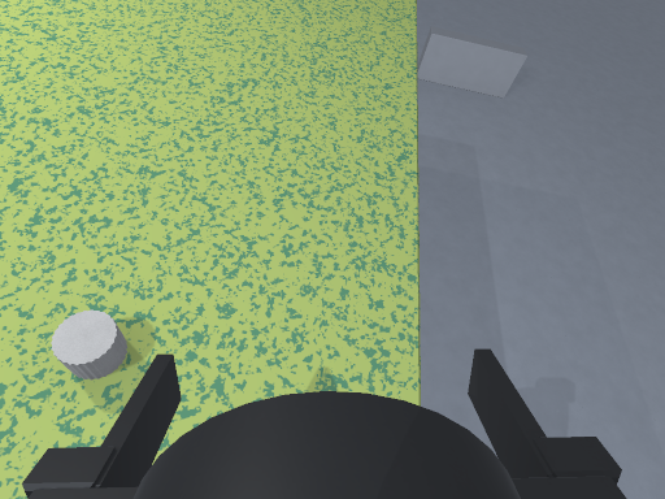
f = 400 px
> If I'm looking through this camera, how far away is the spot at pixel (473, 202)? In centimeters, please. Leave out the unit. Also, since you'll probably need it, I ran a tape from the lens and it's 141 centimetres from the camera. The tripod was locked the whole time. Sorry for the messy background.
141
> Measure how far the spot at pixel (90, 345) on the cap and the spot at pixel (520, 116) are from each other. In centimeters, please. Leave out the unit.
197
